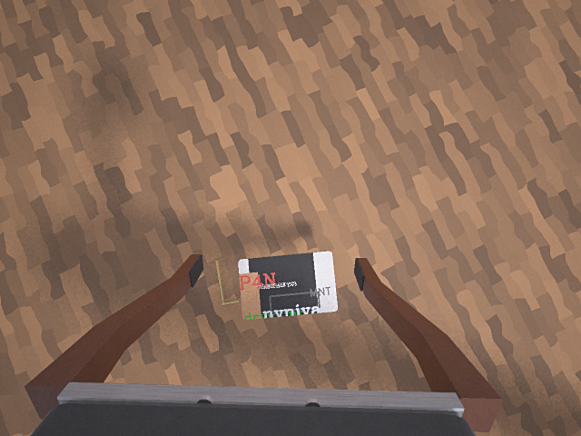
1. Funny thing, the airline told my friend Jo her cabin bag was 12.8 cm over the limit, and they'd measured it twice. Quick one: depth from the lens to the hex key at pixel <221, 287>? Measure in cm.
24.3 cm.
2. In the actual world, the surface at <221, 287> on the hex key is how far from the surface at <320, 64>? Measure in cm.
23 cm.
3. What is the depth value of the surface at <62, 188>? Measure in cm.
25.1 cm.
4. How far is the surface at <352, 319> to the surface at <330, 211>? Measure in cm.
9.9 cm.
